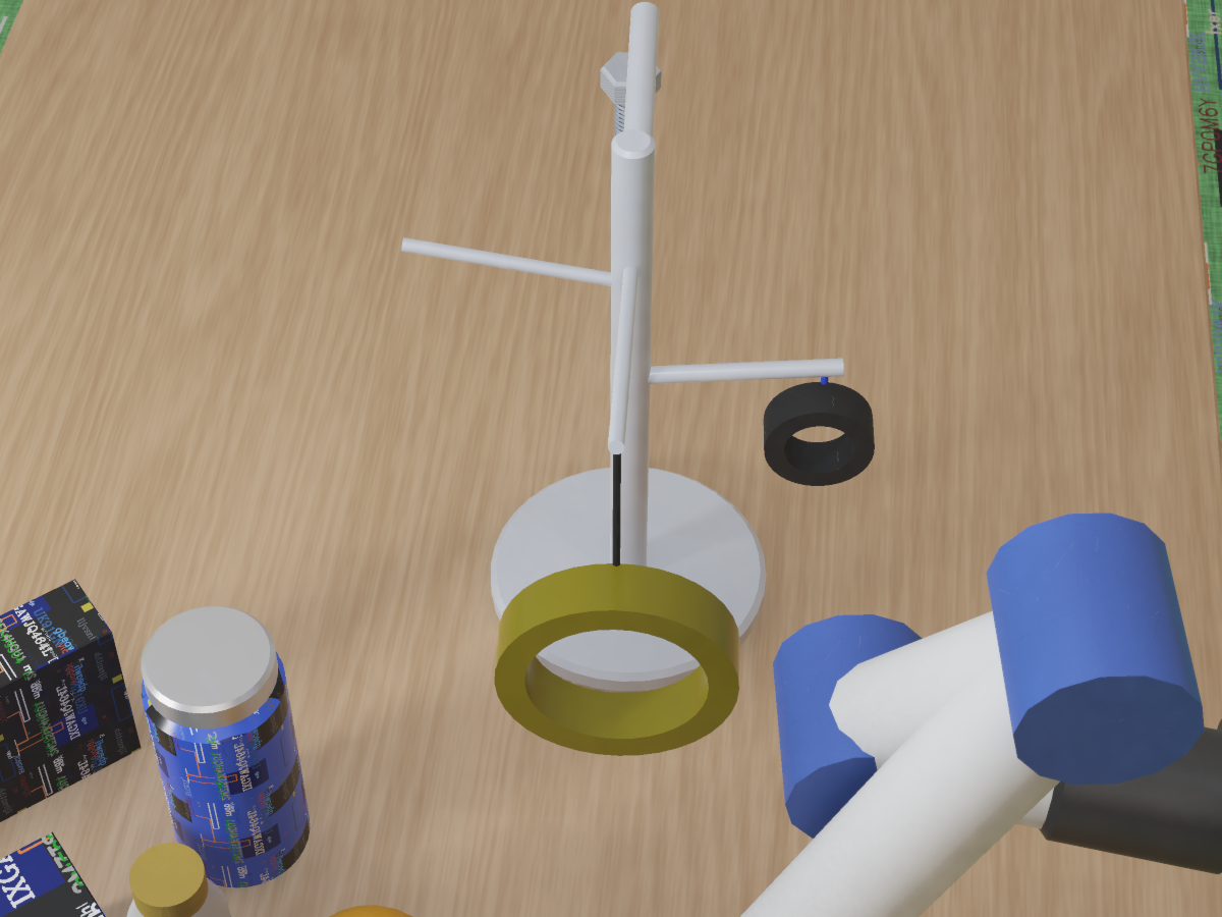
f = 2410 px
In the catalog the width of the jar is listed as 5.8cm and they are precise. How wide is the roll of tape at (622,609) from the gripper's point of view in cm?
9.8
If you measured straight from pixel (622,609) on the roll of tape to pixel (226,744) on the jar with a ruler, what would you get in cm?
17.8
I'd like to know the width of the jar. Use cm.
5.8
